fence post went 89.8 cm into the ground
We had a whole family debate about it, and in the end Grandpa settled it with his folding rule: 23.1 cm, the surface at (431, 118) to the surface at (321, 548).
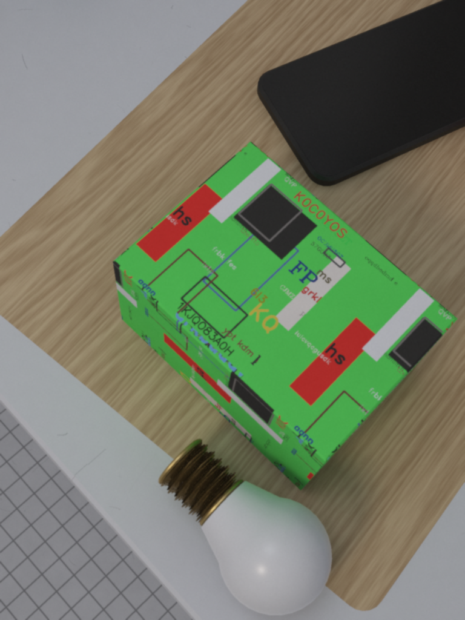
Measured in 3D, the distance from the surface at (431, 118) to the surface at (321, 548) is 23.1 cm.
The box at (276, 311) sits 33.1 cm from the camera.
